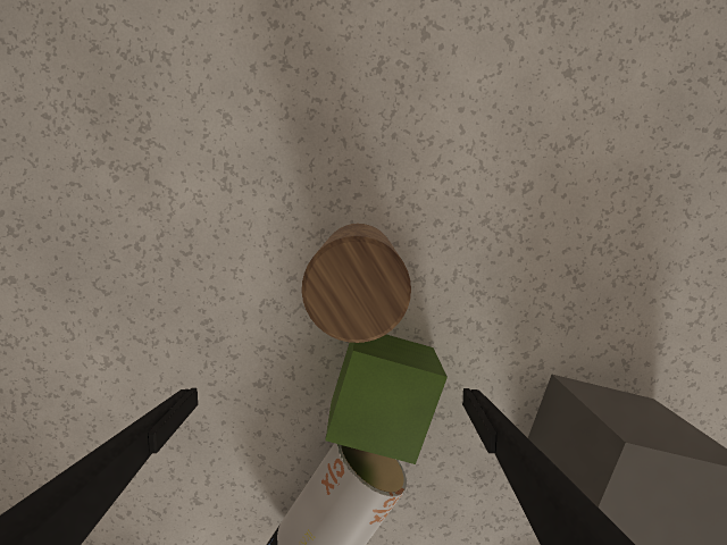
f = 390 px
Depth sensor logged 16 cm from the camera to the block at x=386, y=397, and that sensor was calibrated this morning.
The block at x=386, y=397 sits 16 cm from the camera.
